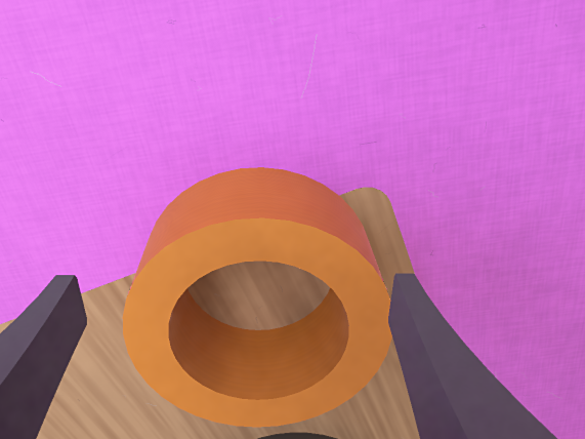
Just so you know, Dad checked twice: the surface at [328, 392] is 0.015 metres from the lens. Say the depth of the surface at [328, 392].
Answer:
Roughly 0.228 metres. The 0.015 metres figure must have the wrong number or unit.
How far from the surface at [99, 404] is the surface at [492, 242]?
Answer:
0.237 metres
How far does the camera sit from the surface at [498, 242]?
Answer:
0.253 metres
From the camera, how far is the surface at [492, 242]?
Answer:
0.253 metres
